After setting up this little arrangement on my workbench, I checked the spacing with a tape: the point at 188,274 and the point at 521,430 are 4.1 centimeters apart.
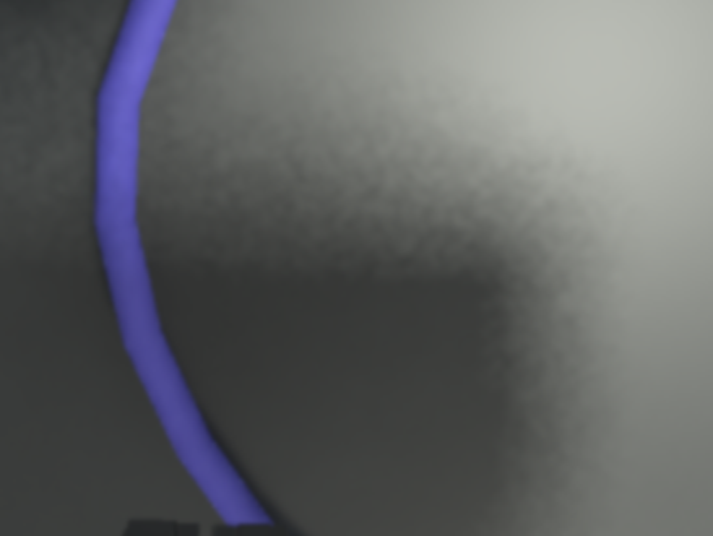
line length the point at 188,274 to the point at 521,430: 4.1 centimeters
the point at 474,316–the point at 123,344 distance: 3.8 centimeters
